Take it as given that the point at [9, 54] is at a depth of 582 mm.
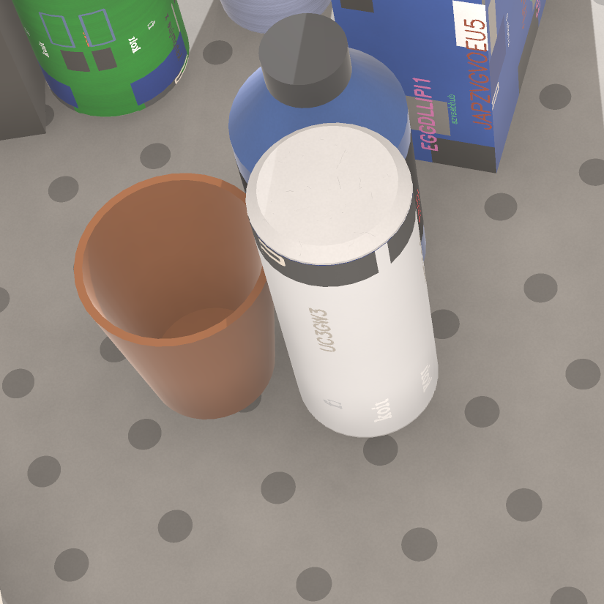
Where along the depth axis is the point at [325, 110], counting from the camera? 495 mm
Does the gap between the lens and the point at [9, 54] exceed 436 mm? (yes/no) yes
